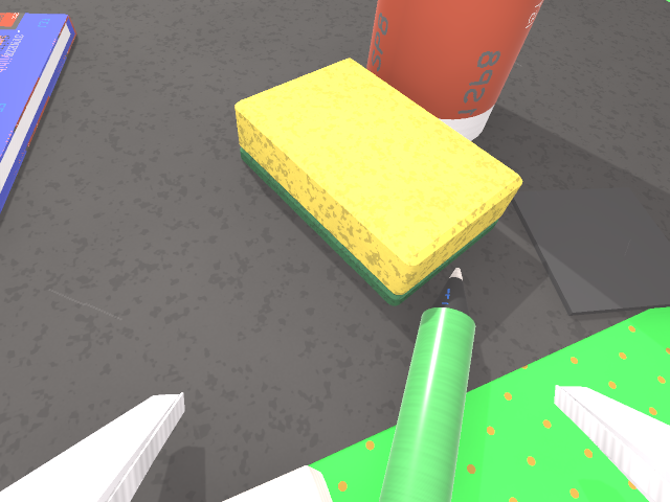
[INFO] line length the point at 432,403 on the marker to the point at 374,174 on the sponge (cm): 6.9
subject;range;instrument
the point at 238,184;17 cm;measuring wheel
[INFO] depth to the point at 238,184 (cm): 17
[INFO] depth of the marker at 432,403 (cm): 10.9
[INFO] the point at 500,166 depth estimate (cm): 14.8
